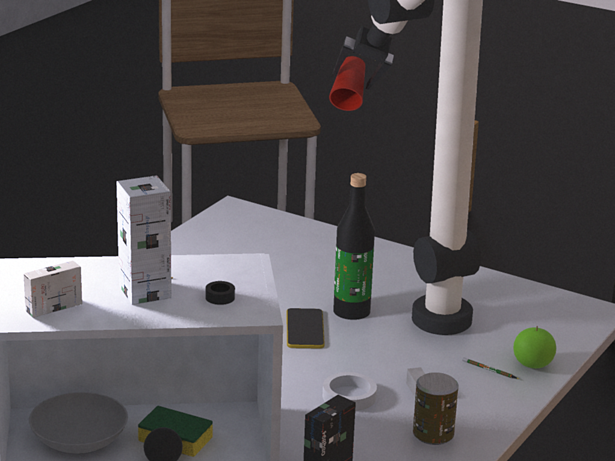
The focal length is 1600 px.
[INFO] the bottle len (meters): 0.31
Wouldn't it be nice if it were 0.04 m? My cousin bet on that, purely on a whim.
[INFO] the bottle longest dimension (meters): 0.31
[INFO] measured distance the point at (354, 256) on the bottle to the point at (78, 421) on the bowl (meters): 0.68
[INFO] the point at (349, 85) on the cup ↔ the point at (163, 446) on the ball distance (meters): 1.03
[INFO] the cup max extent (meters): 0.11
